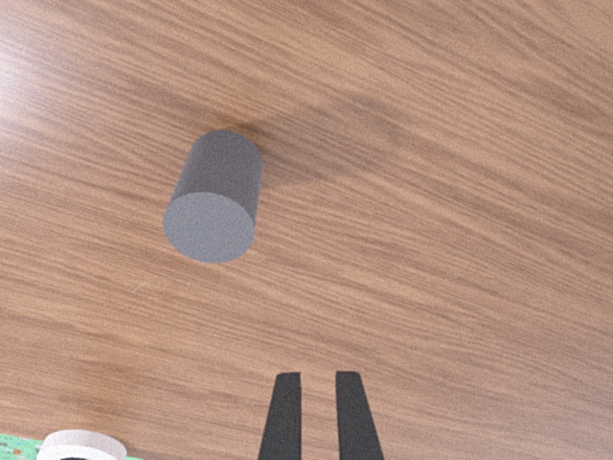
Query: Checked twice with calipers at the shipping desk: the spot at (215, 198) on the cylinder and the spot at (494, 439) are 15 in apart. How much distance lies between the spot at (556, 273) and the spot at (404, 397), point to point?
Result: Approx. 6.3 in
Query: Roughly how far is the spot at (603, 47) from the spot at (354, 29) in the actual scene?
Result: Approx. 4.3 in
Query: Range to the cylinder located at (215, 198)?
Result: Approx. 6.7 in
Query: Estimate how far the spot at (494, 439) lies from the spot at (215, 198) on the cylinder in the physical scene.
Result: 15 in
